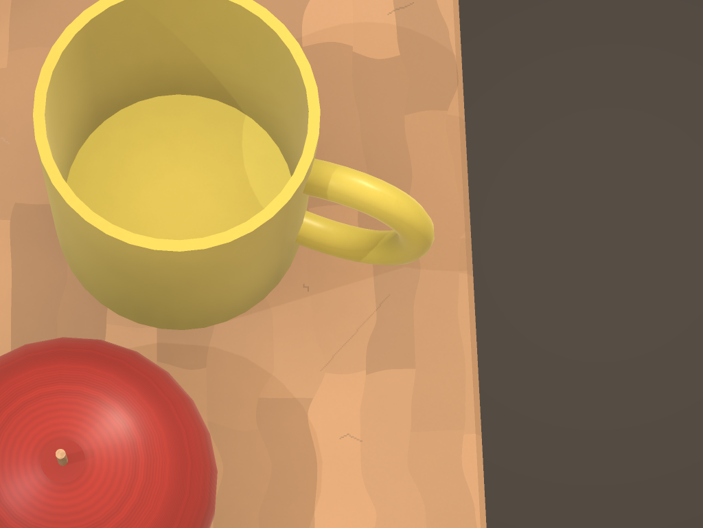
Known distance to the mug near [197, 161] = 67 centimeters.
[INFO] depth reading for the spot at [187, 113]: 67 centimeters
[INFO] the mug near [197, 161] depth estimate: 67 centimeters
